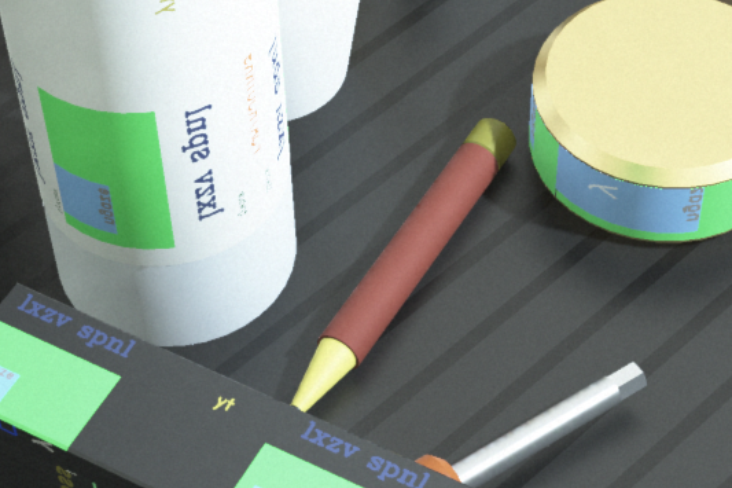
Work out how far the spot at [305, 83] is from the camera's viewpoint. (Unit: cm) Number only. 66.7
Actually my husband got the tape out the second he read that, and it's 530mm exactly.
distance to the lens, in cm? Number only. 53
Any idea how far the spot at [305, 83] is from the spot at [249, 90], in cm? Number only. 8.8
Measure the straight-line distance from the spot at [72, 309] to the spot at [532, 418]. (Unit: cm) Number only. 11.3
